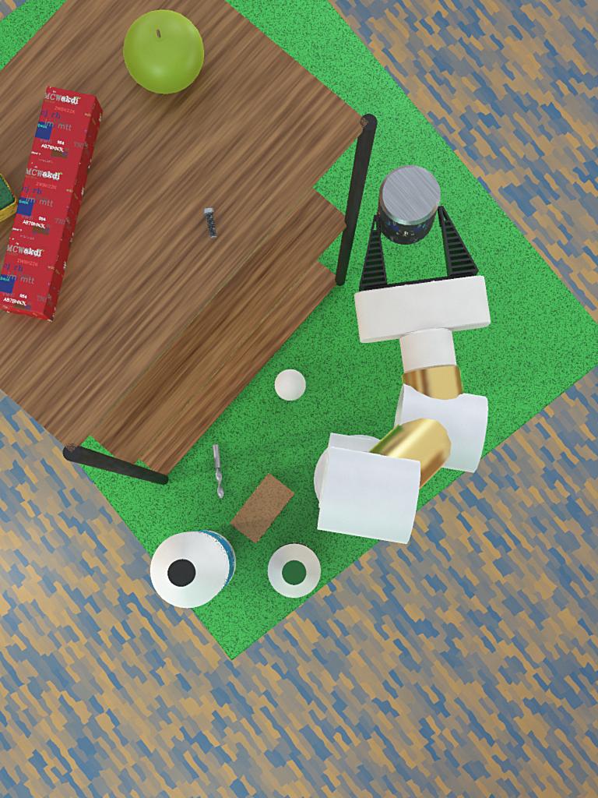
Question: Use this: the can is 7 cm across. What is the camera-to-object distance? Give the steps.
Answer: True span = 7.0 cm (given)
Edge pixels: (378, 197), (436, 212)
Apparent span = √((436 − 378)² + (212 − 197)²) = 60 px
Focal length ≈ 1120 px
Depth = focal length × true span / apparent span = 1120 × 7.0 / 60 = 130.7 cm
